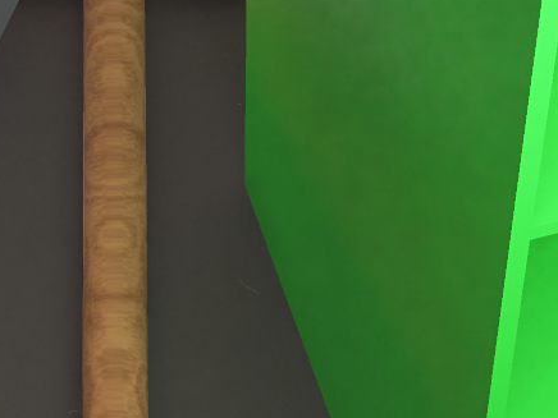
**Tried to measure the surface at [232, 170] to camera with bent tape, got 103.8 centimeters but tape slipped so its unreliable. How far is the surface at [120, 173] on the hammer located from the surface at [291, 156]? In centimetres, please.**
10.6 centimeters

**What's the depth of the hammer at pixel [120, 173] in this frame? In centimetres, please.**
129.6 centimeters

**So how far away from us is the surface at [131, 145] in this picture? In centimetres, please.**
130.6 centimeters

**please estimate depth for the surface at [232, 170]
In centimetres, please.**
132.9 centimeters

